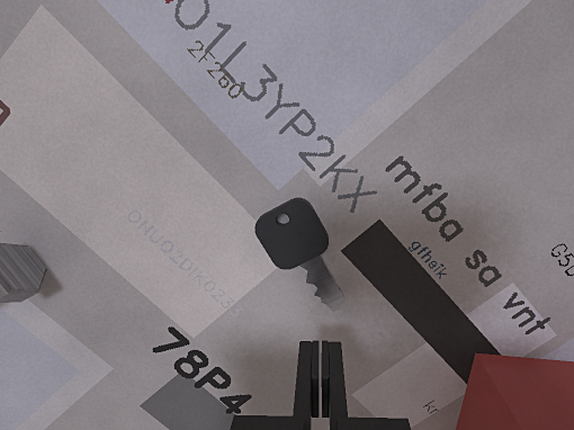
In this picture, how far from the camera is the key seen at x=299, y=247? 11 cm.
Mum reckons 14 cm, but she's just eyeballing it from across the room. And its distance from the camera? 11 cm.
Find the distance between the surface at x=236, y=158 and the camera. 10.8 cm.
